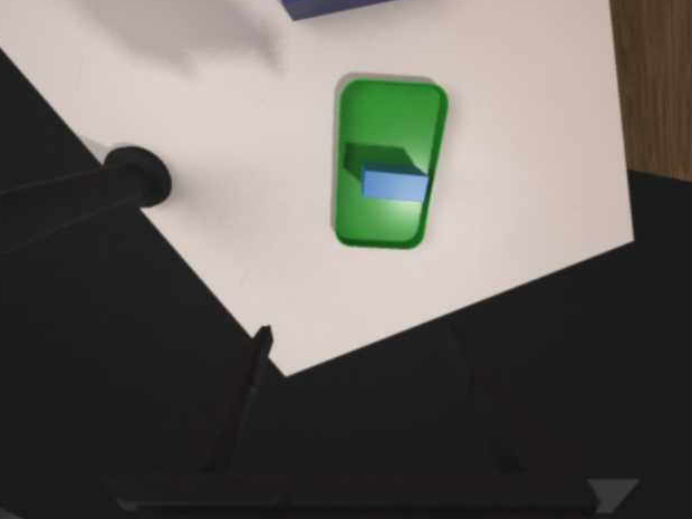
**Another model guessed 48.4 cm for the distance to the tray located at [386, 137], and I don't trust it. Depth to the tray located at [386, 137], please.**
About 41.7 cm

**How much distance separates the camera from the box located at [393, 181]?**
About 35.8 cm

